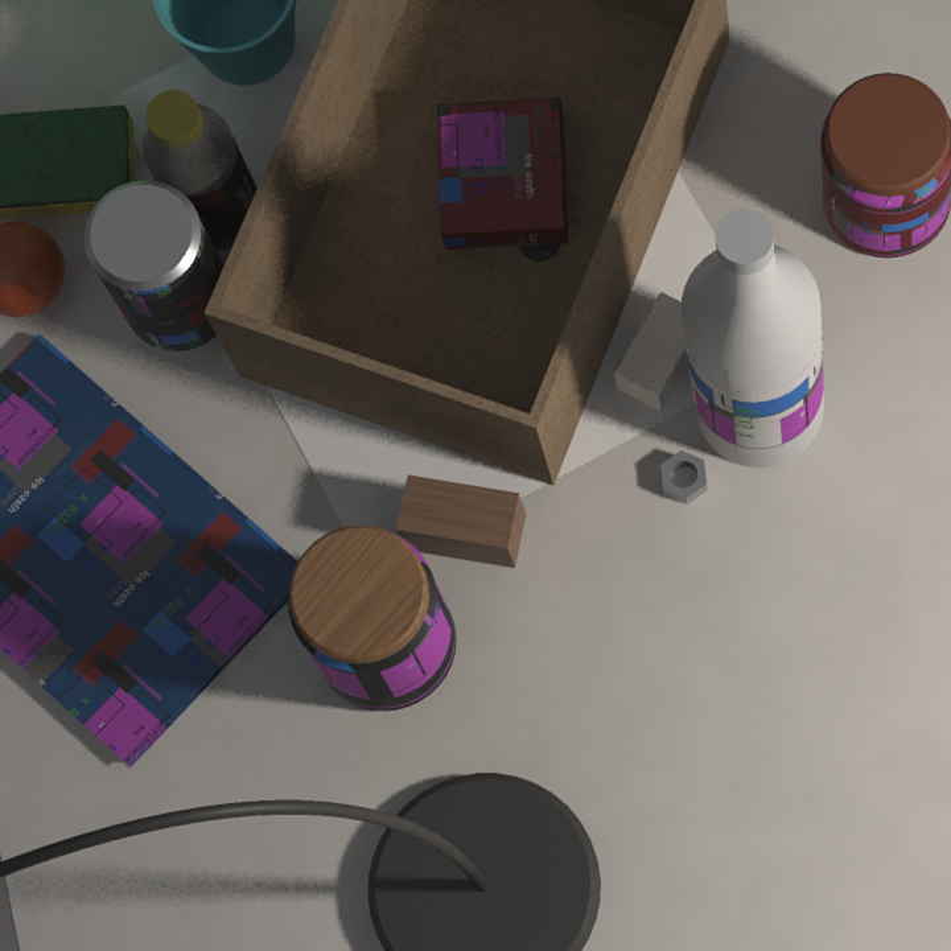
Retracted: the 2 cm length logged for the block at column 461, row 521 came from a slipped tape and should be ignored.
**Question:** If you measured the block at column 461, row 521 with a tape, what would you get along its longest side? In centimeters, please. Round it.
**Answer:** 7

